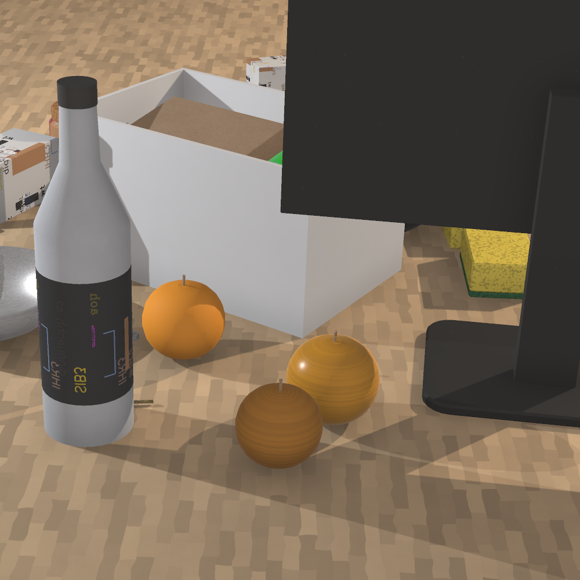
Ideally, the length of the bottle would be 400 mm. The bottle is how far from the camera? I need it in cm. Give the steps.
True size ≈ 30.6 cm
Opposite edges: (78, 76), (86, 446)
Size in pixels = √((86 − 78)² + (446 − 76)²) = 370 px
Focal length ≈ 1280 px
Depth = focal length × true size ÷ size in pixels = 1280 × 30.6 ÷ 370 = 105.9 cm
